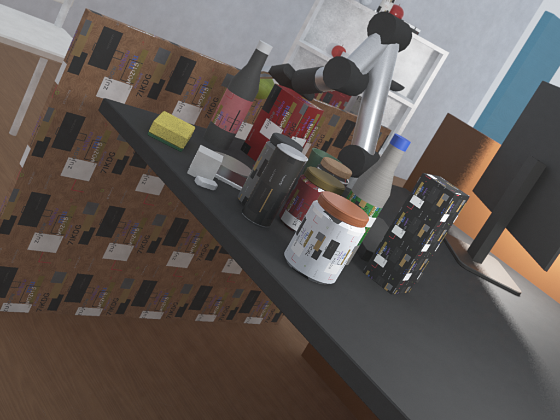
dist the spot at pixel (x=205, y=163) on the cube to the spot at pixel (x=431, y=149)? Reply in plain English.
The segment joining the spot at pixel (x=205, y=163) on the cube and the spot at pixel (x=431, y=149) has a length of 41.2 in.
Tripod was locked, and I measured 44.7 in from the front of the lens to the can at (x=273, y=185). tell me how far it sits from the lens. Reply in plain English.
The can at (x=273, y=185) has a depth from the camera of 44.7 in.
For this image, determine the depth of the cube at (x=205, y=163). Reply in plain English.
The cube at (x=205, y=163) has a depth from the camera of 48.1 in.
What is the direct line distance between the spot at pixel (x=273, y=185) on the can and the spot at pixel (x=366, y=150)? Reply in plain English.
A straight line from the spot at pixel (x=273, y=185) on the can to the spot at pixel (x=366, y=150) would be 19 in long.
